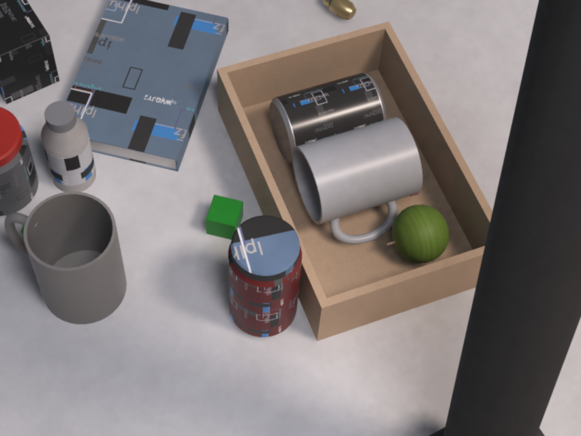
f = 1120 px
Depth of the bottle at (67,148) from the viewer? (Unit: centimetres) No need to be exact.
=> 113 cm
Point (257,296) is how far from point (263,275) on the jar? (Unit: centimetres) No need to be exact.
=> 4 cm
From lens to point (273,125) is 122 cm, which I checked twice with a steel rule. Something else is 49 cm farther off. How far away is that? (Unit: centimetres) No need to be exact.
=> 171 cm
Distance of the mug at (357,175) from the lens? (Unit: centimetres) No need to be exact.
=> 111 cm
